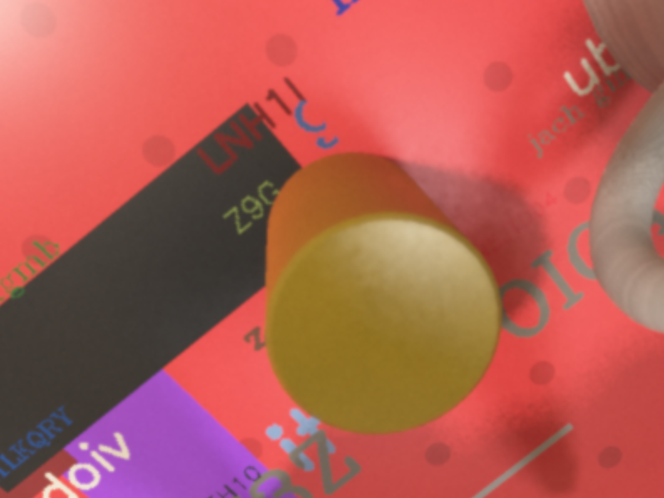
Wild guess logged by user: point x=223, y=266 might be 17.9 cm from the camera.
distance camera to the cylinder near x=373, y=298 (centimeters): 9.4
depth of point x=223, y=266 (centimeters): 14.1
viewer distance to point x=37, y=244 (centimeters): 13.7
